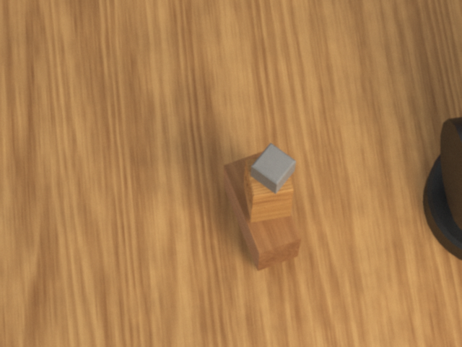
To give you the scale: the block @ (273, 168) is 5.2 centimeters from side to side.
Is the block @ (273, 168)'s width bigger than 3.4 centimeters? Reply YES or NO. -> YES.
